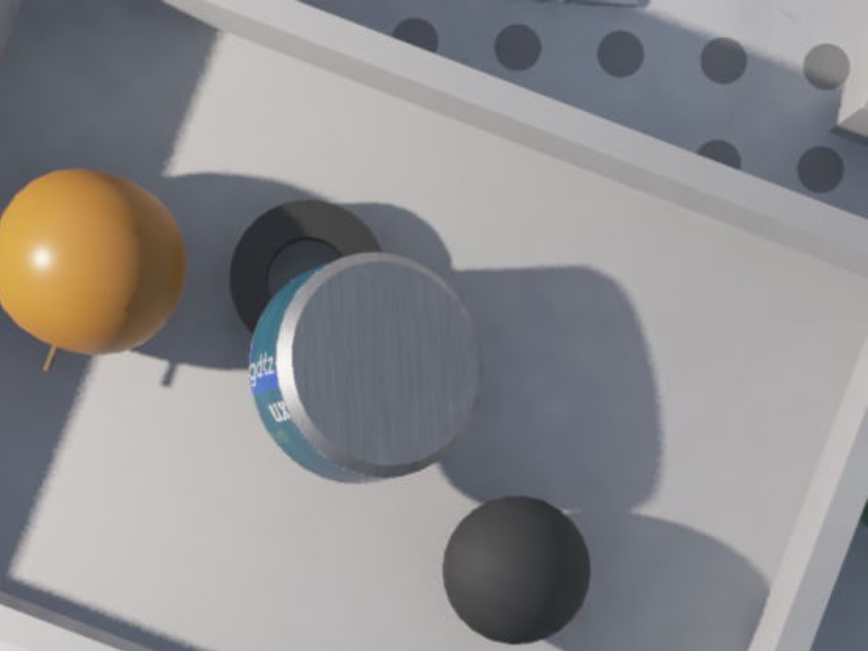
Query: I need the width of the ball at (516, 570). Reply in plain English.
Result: 0.06 m wide.
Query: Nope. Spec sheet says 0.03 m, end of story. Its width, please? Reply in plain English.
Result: 0.03 m wide.
